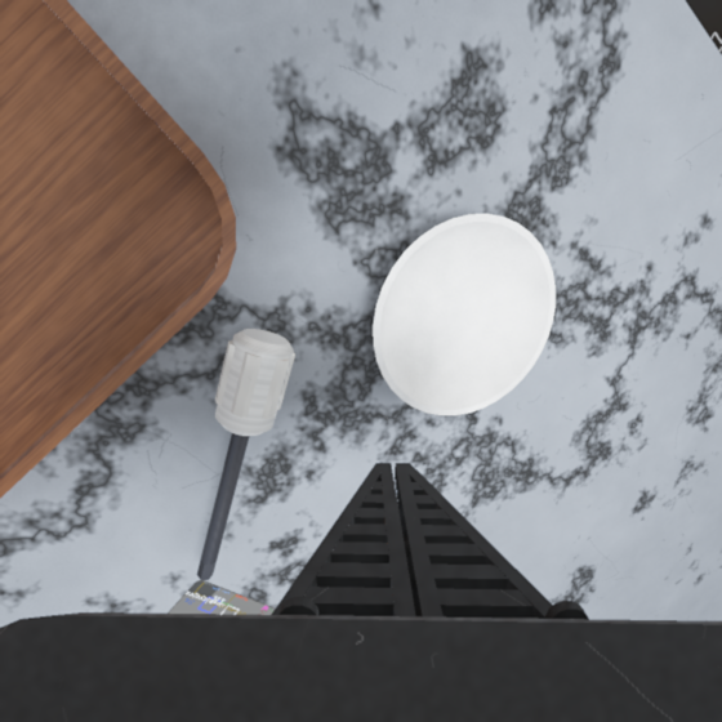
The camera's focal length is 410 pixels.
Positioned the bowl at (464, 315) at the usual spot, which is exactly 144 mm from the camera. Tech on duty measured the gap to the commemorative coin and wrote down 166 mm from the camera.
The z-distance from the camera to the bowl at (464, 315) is 144 mm.
